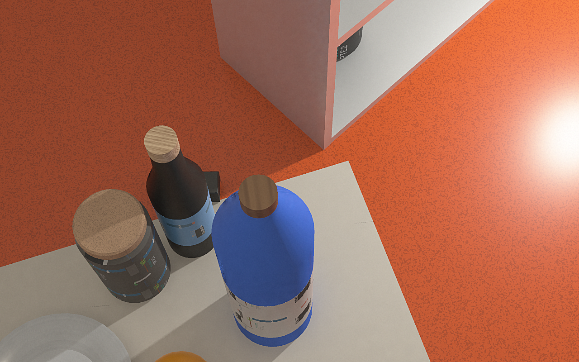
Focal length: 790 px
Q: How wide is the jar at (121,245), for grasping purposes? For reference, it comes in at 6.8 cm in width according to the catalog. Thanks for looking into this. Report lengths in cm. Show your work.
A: Actual span ≈ 6.8 cm (your figure)
Answer: 6.8 cm
